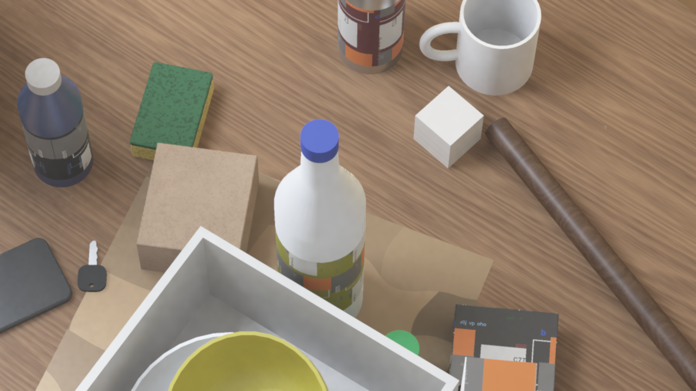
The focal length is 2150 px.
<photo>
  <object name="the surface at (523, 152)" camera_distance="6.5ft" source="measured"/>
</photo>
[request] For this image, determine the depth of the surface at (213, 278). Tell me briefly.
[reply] 6.2ft.
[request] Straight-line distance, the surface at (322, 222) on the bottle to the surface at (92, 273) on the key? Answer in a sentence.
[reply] It comes to 1ft.
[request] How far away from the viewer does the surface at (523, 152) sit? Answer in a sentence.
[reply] The camera is 6.5ft from the surface at (523, 152).
